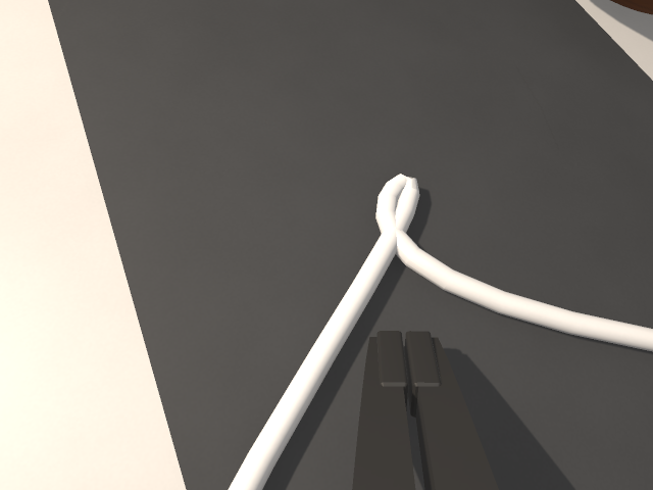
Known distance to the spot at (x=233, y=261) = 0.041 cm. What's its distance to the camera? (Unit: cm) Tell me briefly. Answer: It looks closer to 11 cm, so I'd double-check that 0.041 cm.
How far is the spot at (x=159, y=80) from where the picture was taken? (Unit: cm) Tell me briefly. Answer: 14 cm from the camera.
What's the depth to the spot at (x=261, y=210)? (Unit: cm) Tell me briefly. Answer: It's about 12 cm away.
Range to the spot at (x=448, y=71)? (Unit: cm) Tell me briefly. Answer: 15 cm, roughly.
